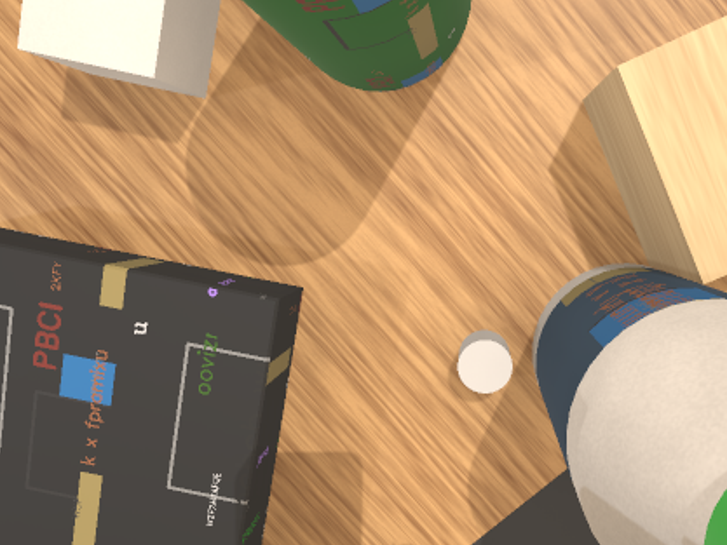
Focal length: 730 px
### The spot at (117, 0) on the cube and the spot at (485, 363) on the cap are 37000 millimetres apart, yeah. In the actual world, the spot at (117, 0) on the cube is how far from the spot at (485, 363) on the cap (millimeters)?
37000 millimetres can't be right. It looks like about 135 millimetres.

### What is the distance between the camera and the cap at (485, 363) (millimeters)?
I'd say 206 millimetres.

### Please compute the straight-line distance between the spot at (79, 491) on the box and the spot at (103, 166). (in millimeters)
My estimate is 99 millimetres.

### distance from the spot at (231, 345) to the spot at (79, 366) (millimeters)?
The distance is about 44 millimetres.

